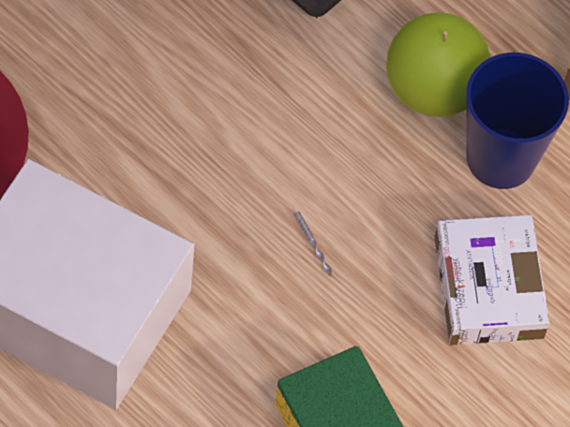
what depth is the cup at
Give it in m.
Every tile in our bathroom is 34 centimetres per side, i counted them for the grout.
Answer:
2.07 m
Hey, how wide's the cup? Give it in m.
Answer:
0.07 m
